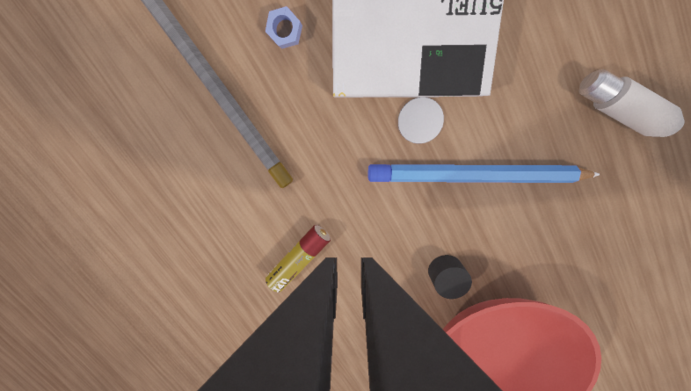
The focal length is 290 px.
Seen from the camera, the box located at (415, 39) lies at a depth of 0.136 meters.
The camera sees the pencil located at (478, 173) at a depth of 0.165 meters.
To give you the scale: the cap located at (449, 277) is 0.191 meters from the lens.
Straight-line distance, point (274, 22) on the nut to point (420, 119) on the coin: 0.1 meters.
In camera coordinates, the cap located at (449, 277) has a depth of 0.191 meters.
